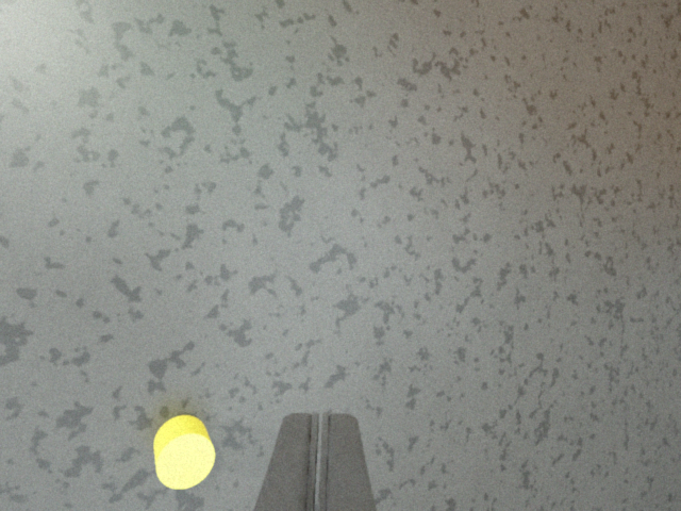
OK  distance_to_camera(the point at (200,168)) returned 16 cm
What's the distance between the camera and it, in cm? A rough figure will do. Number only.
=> 16
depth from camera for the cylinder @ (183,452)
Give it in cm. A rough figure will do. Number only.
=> 14
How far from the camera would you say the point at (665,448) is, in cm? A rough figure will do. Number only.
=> 32
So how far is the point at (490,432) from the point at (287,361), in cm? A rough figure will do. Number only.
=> 13
